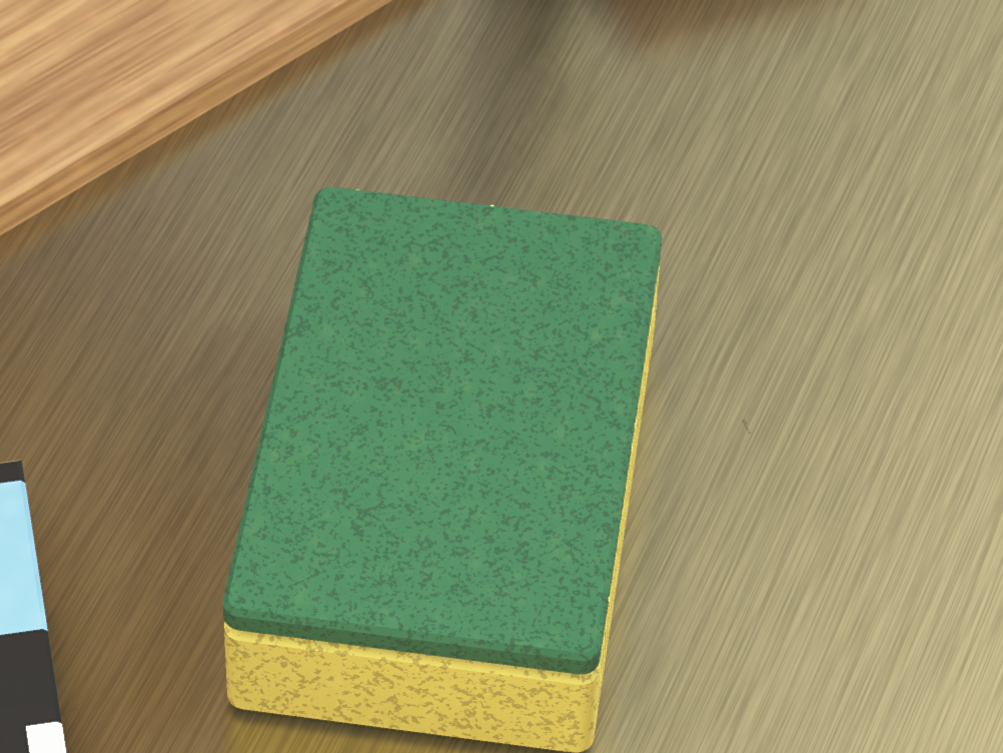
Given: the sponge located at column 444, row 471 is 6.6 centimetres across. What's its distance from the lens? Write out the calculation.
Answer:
Actual size ~ 6.6 cm (from the question)
Endpoints: (260, 439), (629, 494)
Size in pixels = sqrt((629 - 260)**2 + (494 - 439)**2) = 373 px
Focal length ~ 3920 px
Depth = focal length * actual size / size in pixels = 3920 * 6.6 / 373 = 69.4 cm
